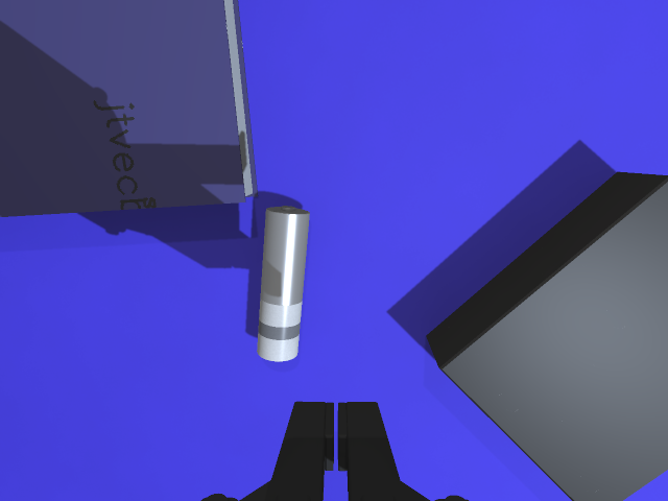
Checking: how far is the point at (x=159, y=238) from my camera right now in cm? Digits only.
19.7

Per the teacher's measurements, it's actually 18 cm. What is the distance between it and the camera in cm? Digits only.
18

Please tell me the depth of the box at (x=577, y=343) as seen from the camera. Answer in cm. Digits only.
15.2

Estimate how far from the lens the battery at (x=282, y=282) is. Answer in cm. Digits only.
16.5

